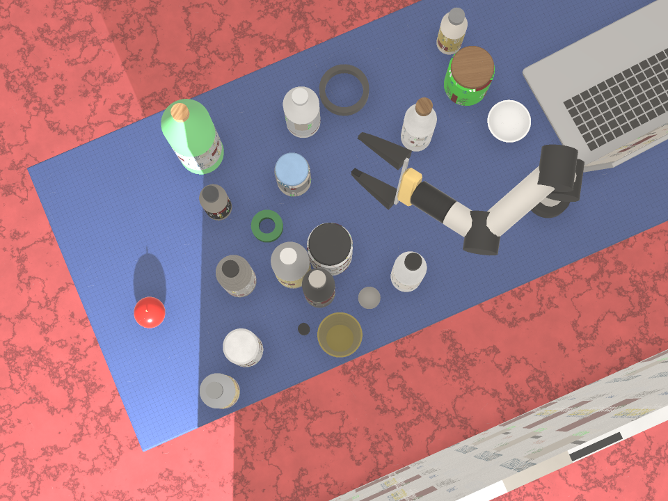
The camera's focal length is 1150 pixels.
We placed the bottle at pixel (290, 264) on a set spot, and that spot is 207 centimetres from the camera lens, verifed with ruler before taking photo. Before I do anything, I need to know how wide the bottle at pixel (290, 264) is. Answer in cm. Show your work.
Depth = 207.0 cm (your figure)
Endpoints: (273, 269), (309, 260)
Size in the image = sqrt((309 - 273)^2 + (269 - 260)^2) = 37 px
Actual size = depth * size in the image / focal length = 207.0 * 37 / 1150 = 6.7 cm
